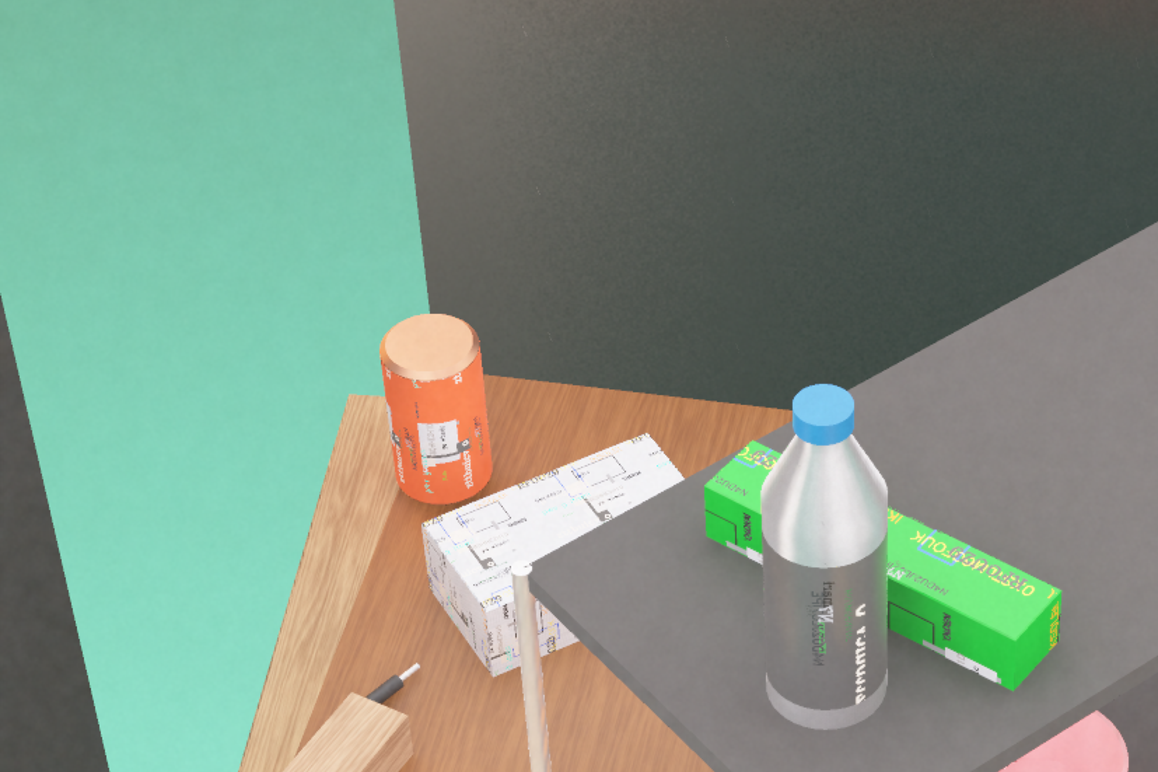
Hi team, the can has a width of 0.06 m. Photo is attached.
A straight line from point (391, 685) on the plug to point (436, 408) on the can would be 0.18 m long.
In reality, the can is 0.06 m wide.
